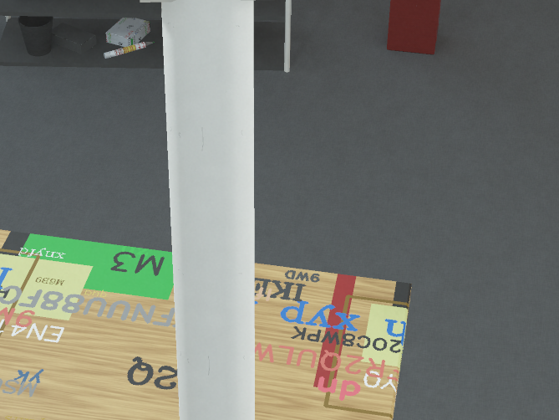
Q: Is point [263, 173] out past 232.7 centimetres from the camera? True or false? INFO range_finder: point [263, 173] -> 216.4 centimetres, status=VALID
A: False
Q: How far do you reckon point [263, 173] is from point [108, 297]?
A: ~123.9 centimetres
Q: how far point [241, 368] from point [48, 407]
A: ~38.1 centimetres
